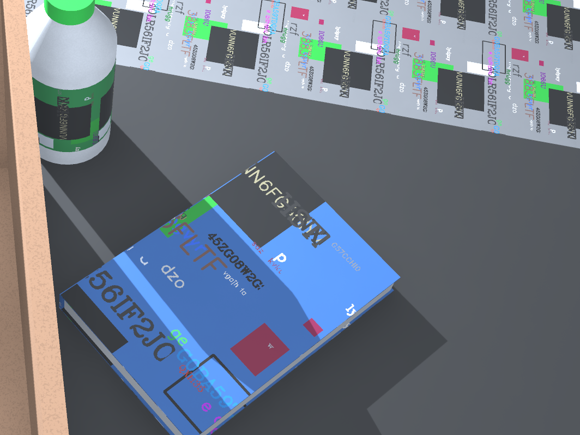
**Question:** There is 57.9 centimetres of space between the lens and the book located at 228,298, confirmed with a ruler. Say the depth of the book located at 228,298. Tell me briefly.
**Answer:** Along the camera's viewing axis, the book located at 228,298 is 57.9 centimetres out.

